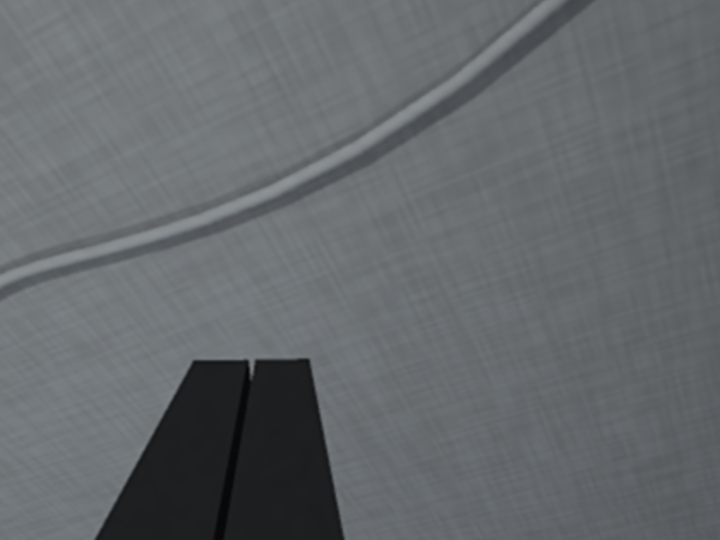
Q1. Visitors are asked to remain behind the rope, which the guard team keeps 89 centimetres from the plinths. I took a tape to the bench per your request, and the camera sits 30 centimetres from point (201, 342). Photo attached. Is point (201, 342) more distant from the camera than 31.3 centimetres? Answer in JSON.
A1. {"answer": false}

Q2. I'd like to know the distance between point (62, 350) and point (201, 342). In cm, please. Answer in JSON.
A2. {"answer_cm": 6.1}

